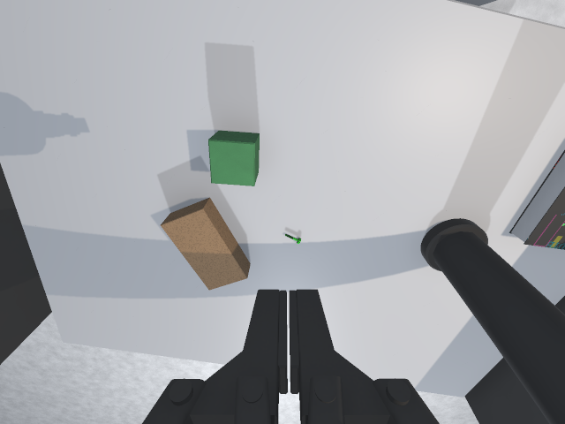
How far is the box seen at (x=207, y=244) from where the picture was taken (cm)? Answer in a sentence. The scene depth at the box seen at (x=207, y=244) is 38.1 cm.
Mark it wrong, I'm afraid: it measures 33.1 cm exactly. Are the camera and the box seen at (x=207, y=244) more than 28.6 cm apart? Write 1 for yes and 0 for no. 1
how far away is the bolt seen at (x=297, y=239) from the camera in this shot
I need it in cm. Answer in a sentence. Along the camera's viewing axis, the bolt seen at (x=297, y=239) is 35.6 cm out.
